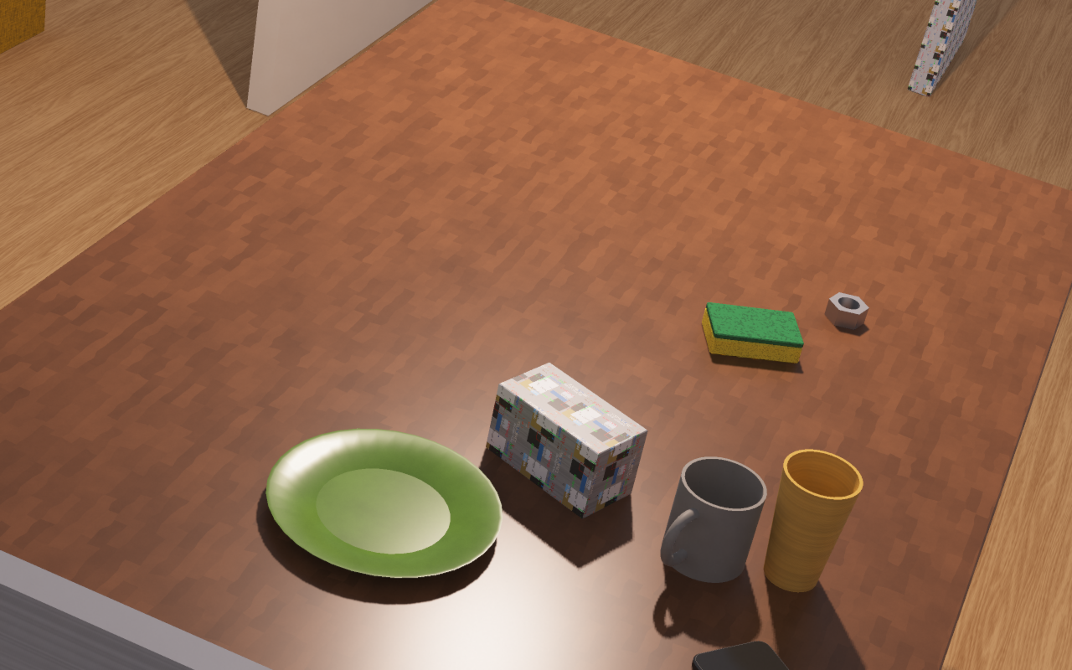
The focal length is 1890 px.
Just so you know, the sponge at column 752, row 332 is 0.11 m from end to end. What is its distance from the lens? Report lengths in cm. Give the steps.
Real size ≈ 11.0 cm (your figure)
Endpoints: (703, 327), (802, 338)
Size in pixels = √((802 - 703)² + (338 - 327)²) = 100 px
Depth = focal length · real size / size in pixels = 1890 · 11.0 / 100 = 207.9 cm
